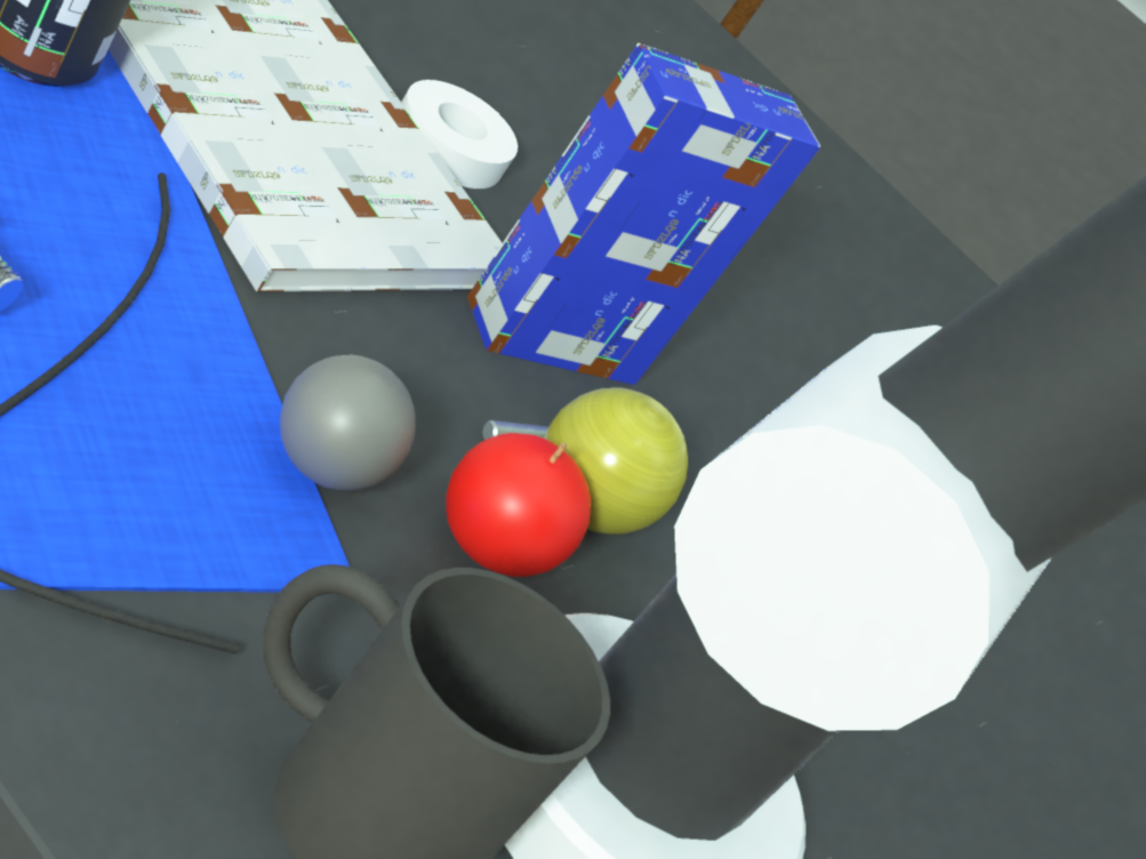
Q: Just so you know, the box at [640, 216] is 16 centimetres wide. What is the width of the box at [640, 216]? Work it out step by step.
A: True size = 16.0 cm (as stated)
So the width is 16.0 cm.
